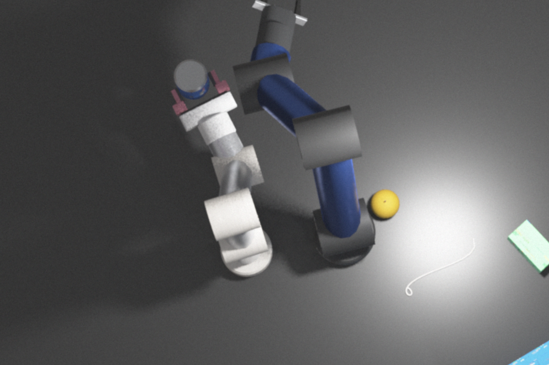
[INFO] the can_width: 0.06 m.
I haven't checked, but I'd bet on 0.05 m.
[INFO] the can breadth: 0.06 m.
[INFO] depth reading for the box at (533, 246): 3.76 m.
